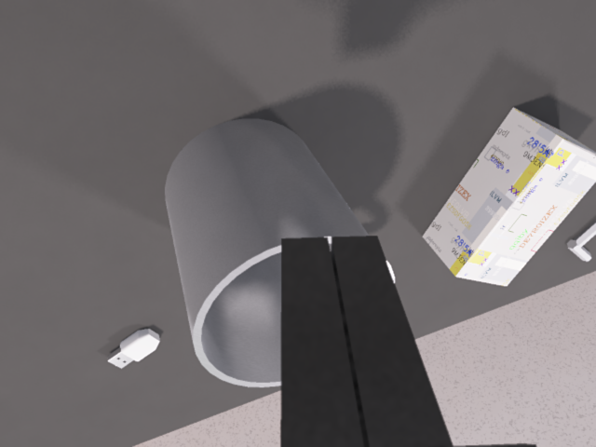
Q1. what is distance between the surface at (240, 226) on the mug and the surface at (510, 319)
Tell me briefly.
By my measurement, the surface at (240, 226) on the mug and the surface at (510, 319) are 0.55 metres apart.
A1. Based on your figure, 0.55 metres.

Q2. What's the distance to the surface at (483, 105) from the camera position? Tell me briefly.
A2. Depth: 0.212 metres.

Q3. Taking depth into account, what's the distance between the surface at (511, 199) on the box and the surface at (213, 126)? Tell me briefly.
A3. Straight line: 0.131 metres.

